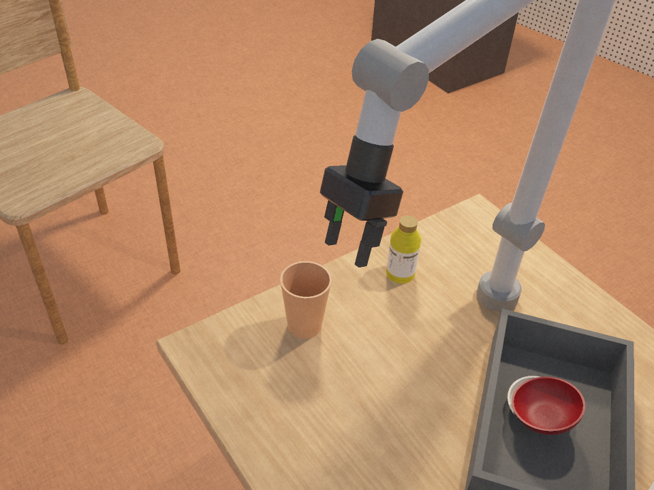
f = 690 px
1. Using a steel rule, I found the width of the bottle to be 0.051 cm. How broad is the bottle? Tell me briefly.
That 0.051 cm doesn't fit this picture. I'd estimate 0.051 meters.
